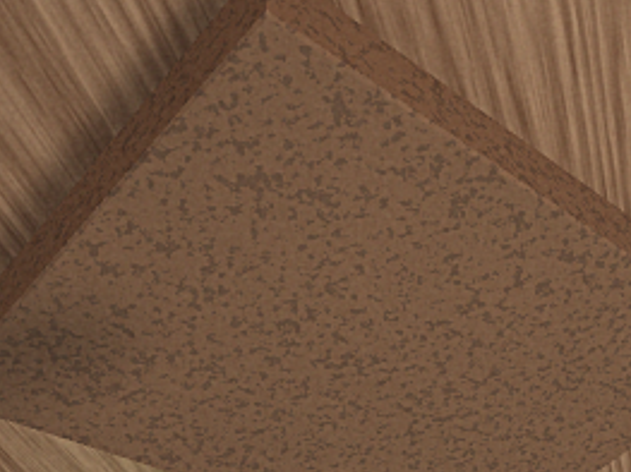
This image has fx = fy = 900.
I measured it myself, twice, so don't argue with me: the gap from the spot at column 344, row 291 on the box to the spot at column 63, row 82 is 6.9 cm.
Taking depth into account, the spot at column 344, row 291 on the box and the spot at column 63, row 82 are 6.9 cm apart.
